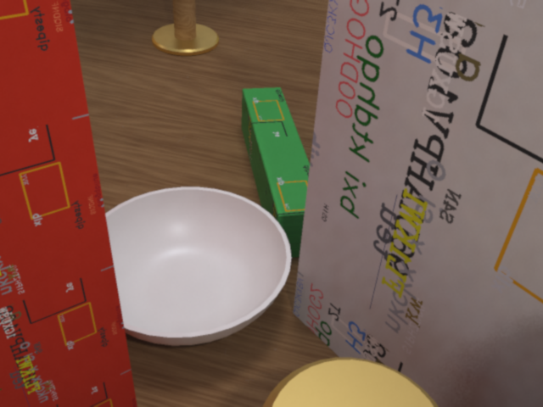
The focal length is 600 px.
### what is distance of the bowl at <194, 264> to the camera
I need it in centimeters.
42.3

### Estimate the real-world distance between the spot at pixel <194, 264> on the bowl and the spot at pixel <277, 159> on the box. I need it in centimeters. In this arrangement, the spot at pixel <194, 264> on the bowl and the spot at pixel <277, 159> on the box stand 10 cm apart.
10

